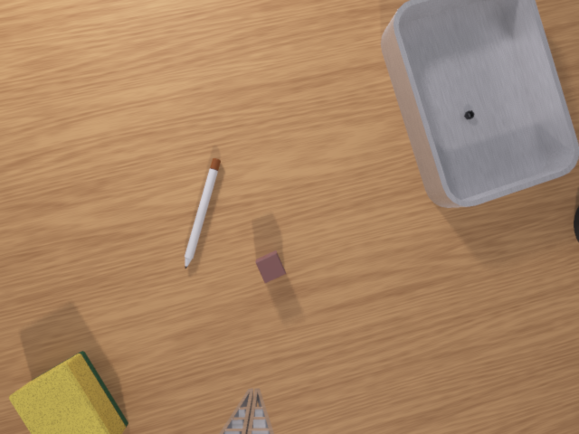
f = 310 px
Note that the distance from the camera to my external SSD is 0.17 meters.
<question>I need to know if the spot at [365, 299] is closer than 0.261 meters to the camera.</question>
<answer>Nope</answer>
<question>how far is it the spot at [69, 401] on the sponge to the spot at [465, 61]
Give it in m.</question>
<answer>That's roughly 0.612 meters.</answer>
